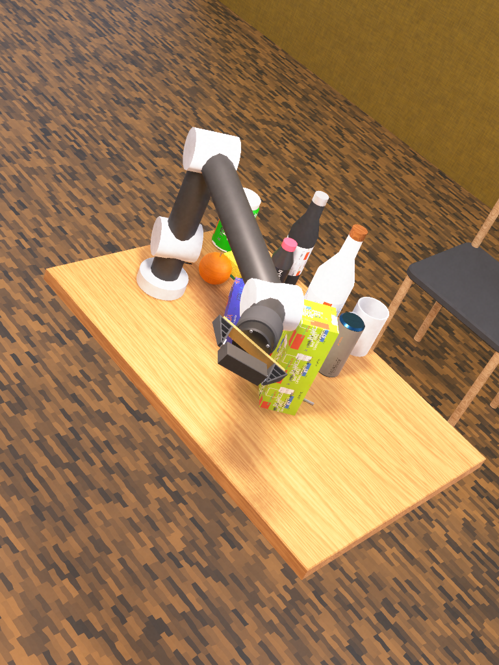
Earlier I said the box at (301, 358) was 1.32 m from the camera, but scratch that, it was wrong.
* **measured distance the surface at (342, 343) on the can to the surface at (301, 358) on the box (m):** 0.18
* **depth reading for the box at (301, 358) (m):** 1.62
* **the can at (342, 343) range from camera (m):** 1.77
